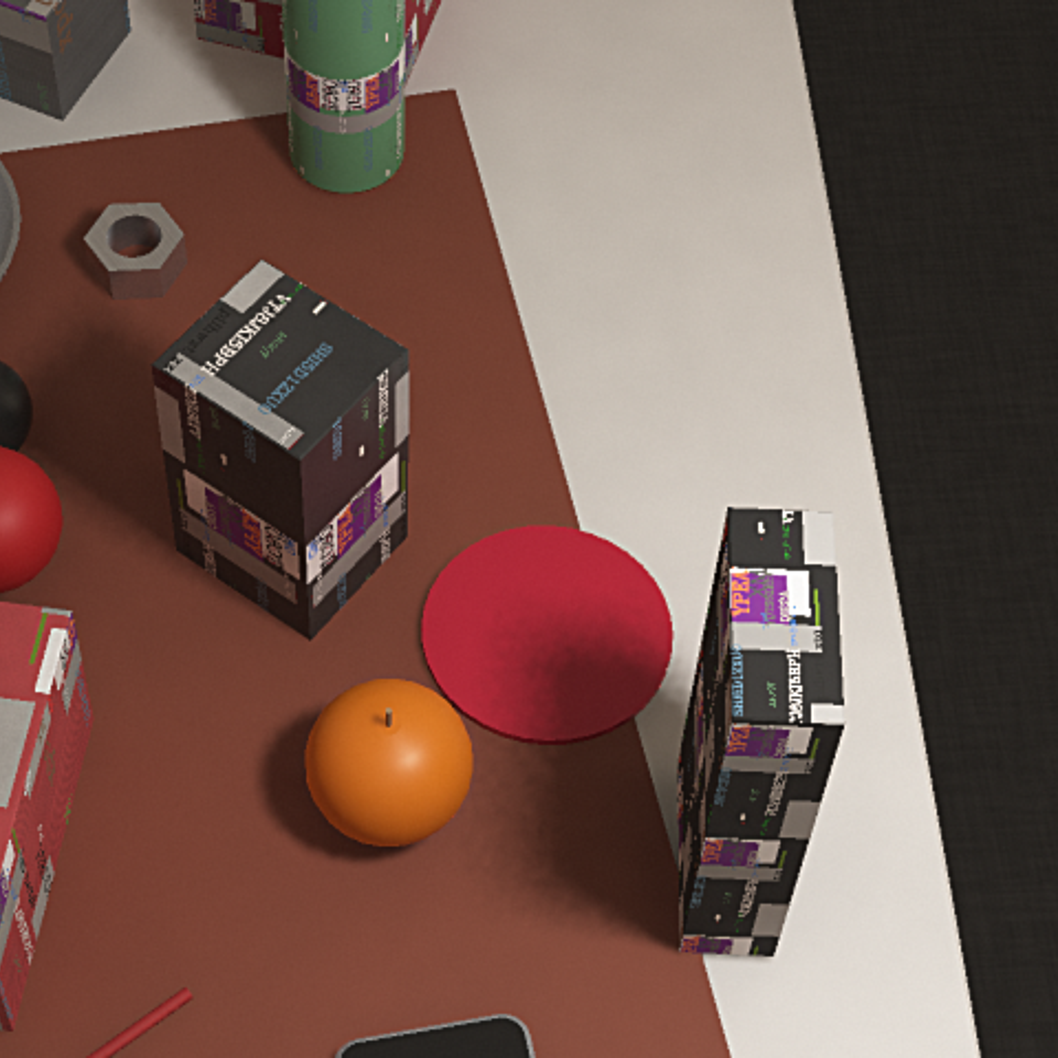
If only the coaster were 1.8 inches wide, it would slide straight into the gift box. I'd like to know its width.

roughly 4 inches

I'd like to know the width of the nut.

Around 1.7 inches across.

